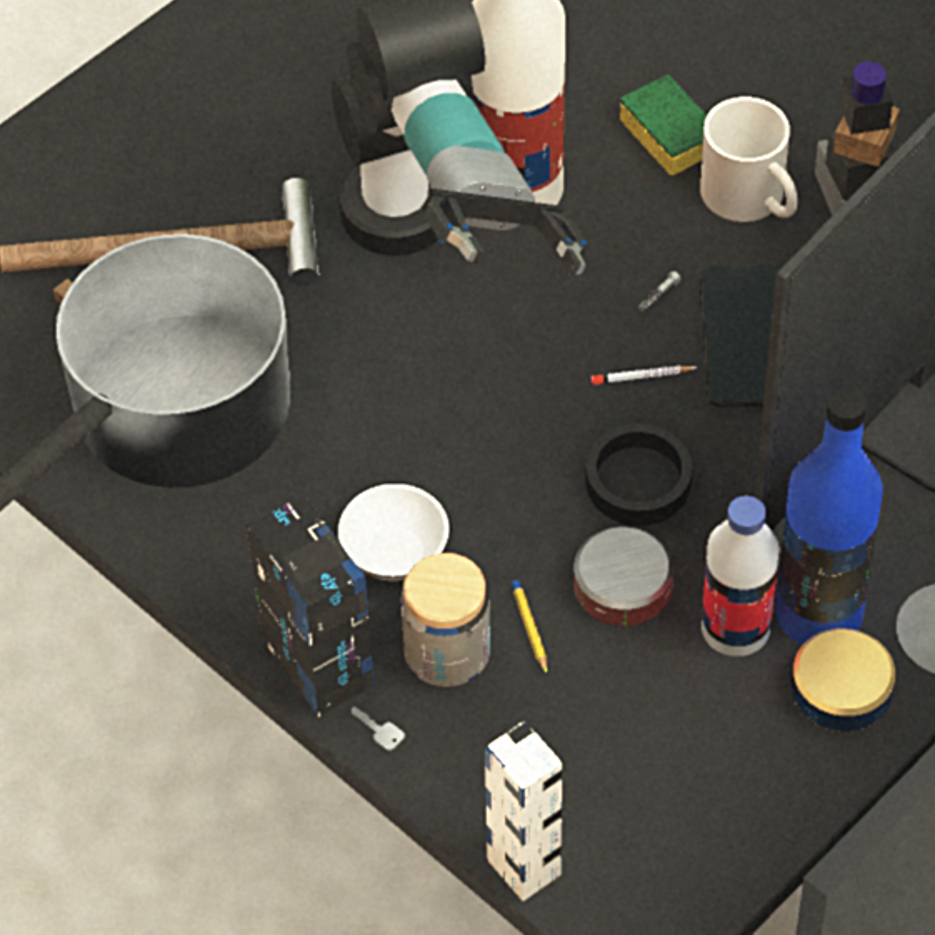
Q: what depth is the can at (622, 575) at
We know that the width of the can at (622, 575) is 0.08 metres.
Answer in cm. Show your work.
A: Real size = 8.0 cm (as stated)
Edge pixels: (574, 576), (672, 576)
Size in pixels = 672 - 574 = 98 px
Focal length ≈ 3070 px
Depth = focal length * real size / size in pixels = 3070 * 8.0 / 98 = 250.6 cm
